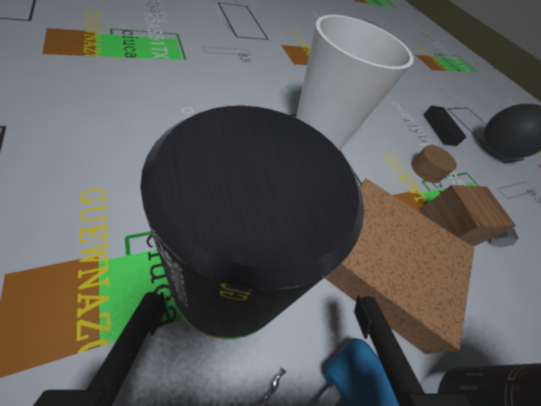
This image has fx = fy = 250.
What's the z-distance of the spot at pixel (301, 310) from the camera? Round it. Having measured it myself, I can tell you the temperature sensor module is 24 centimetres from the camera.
About 17 centimetres from the camera.

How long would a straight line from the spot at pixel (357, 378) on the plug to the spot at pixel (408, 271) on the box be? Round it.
I'd say 7 centimetres.

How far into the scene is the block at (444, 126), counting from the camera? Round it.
Approximately 32 centimetres.

